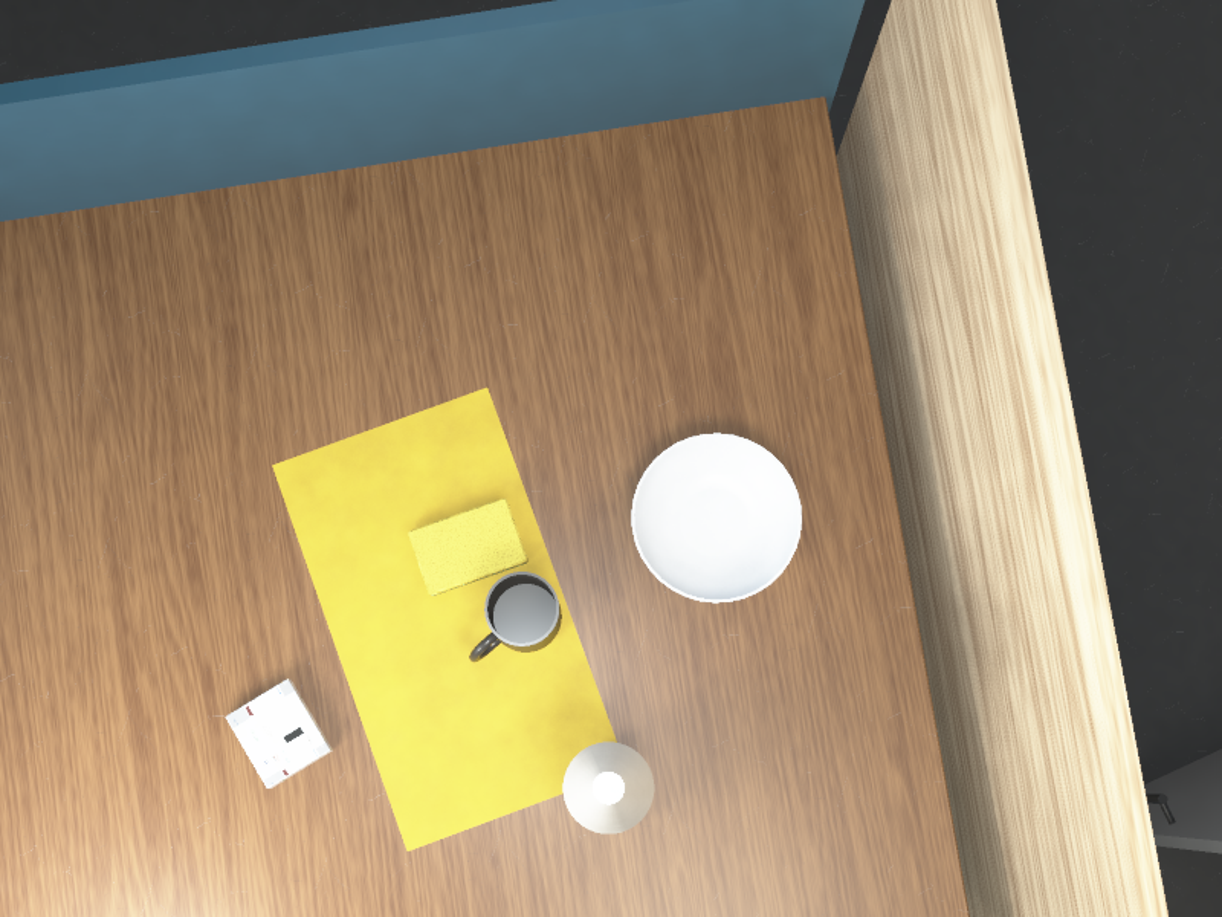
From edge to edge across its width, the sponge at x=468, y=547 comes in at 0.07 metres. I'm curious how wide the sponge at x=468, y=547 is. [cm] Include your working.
Physical size = 7.0 cm, as given
So the width is 7.0 cm.
